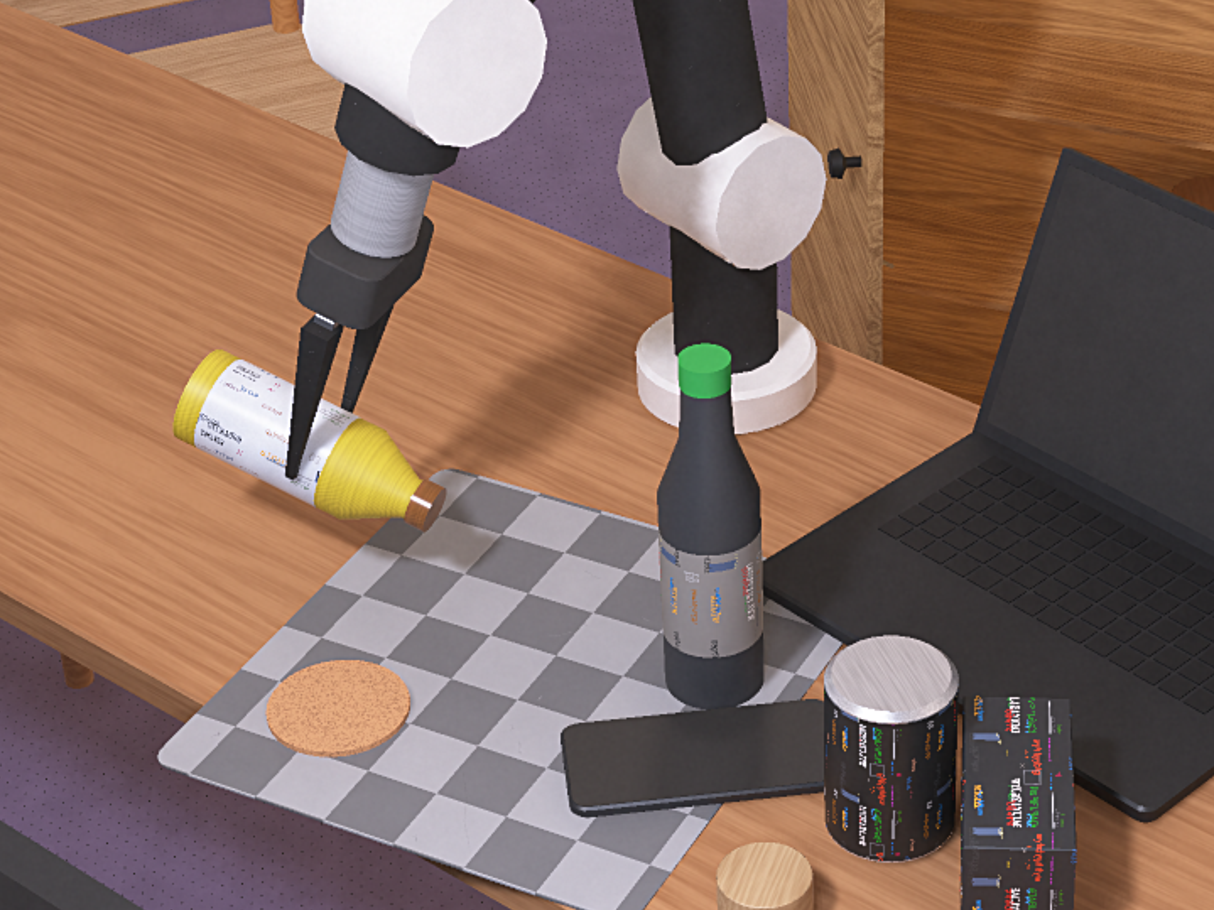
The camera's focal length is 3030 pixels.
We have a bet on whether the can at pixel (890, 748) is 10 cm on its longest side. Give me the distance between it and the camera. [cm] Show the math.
Physical size ≈ 12.6 cm
Edge pixels: (891, 637), (891, 861)
Apparent size = 861 - 637 = 224 px
Depth = focal length × physical size / apparent size = 3030 × 12.6 / 224 = 170.4 cm
